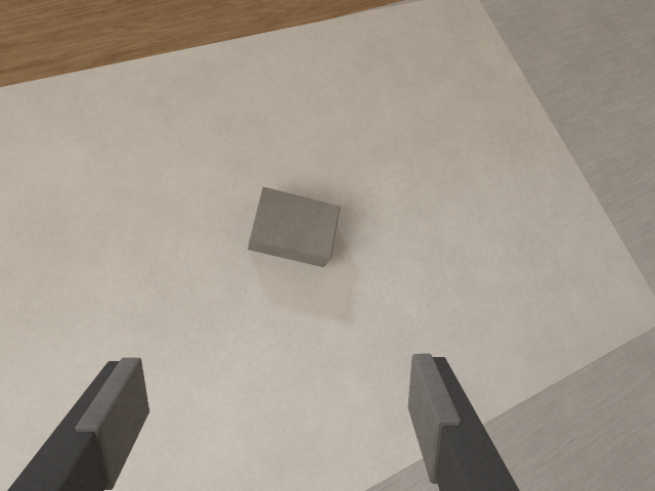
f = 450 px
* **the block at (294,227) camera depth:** 34.8 cm.
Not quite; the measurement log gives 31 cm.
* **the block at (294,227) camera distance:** 31 cm.
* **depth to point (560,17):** 46.7 cm.
